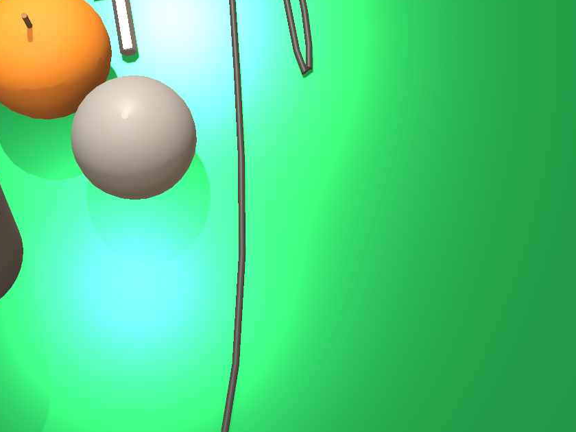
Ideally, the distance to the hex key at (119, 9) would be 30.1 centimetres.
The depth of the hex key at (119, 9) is 50.8 centimetres.
